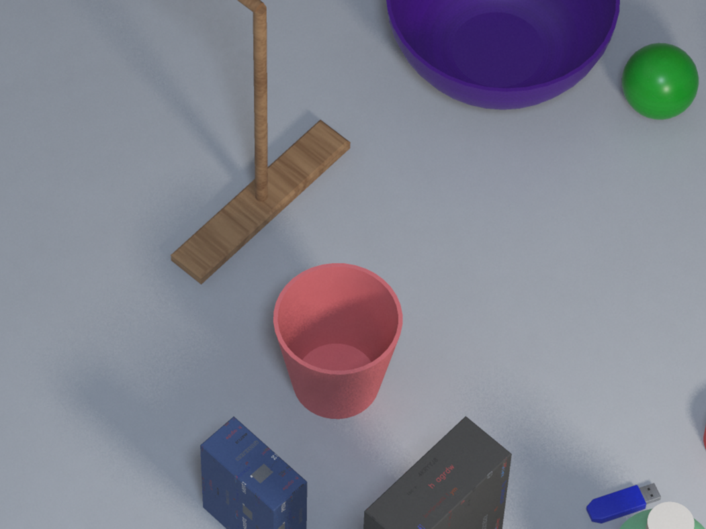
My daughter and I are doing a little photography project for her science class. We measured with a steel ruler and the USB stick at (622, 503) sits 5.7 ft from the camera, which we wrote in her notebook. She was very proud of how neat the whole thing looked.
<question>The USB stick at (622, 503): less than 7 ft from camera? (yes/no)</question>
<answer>yes</answer>
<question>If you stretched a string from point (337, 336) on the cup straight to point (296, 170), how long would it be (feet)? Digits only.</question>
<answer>0.4</answer>
